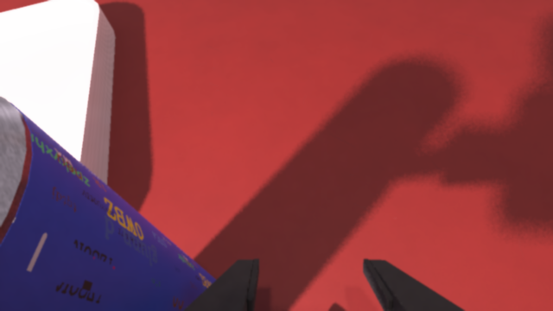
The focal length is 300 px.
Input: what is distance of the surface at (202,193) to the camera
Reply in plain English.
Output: Roughly 183 mm from the viewpoint.
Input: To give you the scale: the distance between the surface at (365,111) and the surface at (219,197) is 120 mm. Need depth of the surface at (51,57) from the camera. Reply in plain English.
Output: Depth: 299 mm.
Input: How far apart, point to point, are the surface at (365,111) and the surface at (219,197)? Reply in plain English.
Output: 120 mm
